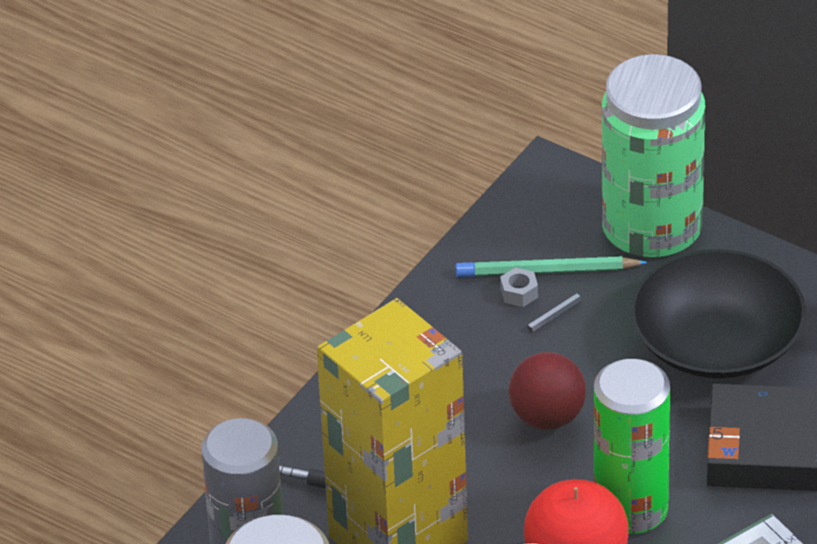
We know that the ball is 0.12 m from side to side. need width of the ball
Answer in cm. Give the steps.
Real span = 12.0 cm (given)
There's nothing to calculate: the width is 12.0 cm.
